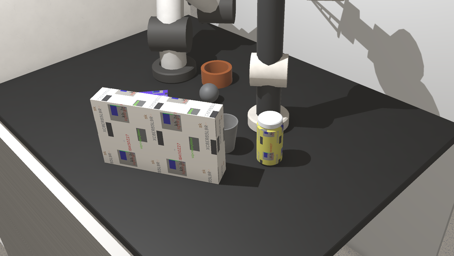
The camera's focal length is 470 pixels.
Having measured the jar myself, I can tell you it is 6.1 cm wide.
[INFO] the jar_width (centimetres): 6.1
